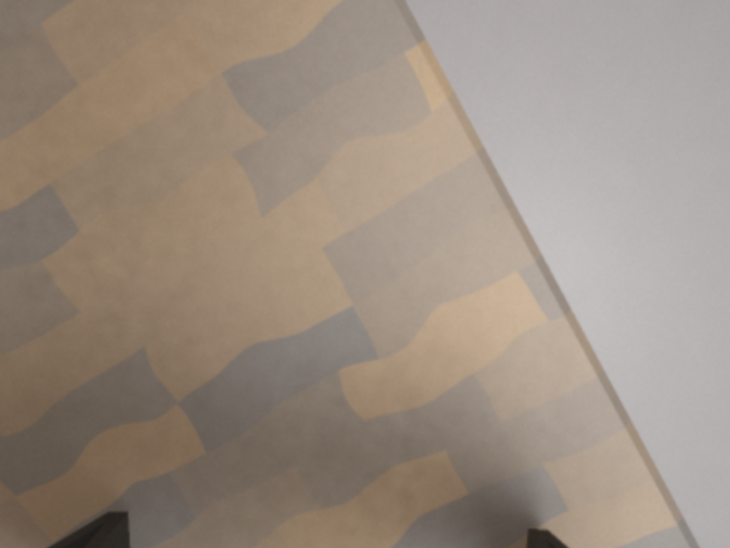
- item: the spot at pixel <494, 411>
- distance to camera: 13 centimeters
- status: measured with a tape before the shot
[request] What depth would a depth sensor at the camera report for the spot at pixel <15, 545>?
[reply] 13.8 centimeters
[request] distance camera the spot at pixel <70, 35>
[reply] 12 centimeters
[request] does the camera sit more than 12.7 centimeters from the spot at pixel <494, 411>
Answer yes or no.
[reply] yes
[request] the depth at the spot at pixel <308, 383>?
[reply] 13 centimeters
